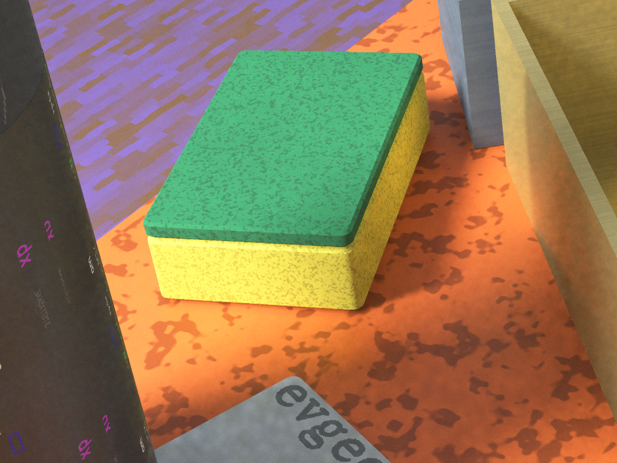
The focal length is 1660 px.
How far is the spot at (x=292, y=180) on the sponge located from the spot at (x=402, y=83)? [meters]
0.064
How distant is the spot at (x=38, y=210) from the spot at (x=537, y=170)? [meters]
0.204
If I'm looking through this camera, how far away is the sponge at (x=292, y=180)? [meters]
0.538
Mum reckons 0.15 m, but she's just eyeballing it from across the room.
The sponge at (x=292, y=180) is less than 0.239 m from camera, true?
Nope.
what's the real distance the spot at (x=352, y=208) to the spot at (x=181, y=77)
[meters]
1.536
